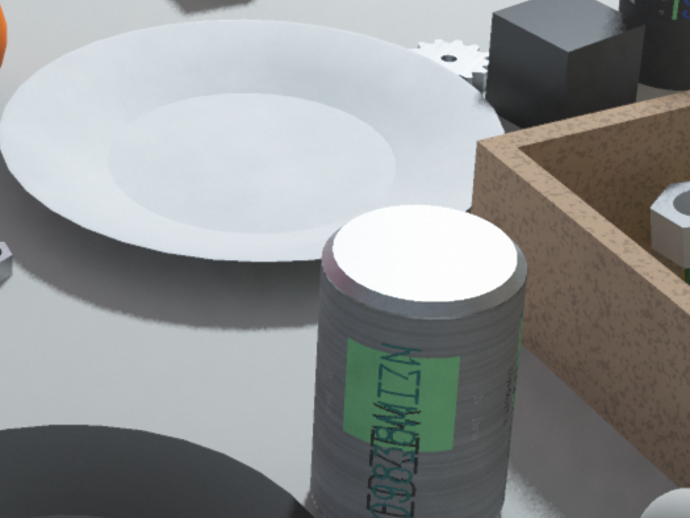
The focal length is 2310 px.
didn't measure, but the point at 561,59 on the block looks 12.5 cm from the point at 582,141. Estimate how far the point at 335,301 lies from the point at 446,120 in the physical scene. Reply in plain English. Measured point to point, the point at 446,120 and the point at 335,301 are 31.9 cm apart.
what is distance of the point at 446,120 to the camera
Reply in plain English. Seen from the camera, the point at 446,120 lies at a depth of 112 cm.
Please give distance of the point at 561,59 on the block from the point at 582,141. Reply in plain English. The direct distance between the point at 561,59 on the block and the point at 582,141 works out to 12.6 cm.
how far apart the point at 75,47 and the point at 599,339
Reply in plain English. The vector from the point at 75,47 to the point at 599,339 has a length of 39.3 cm.
